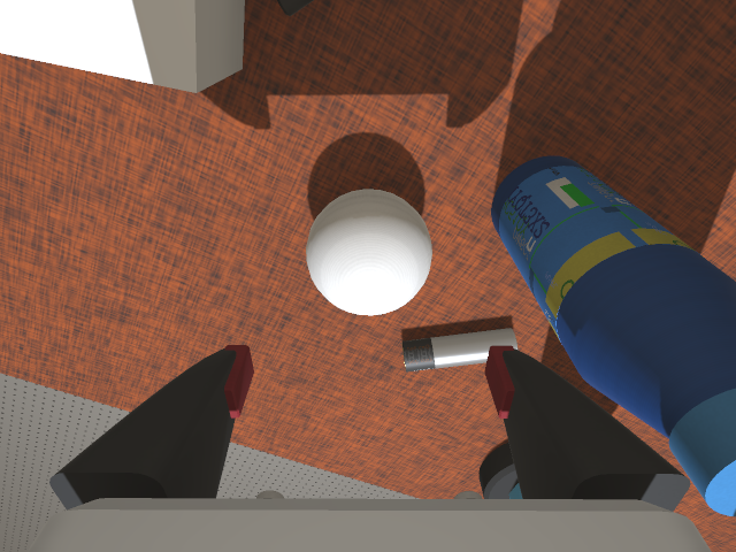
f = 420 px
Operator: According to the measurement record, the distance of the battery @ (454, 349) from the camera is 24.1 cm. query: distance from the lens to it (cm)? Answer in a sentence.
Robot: The stated value is 24.1 cm.
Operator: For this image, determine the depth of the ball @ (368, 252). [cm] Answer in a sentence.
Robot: The camera is 16.3 cm from the ball @ (368, 252).
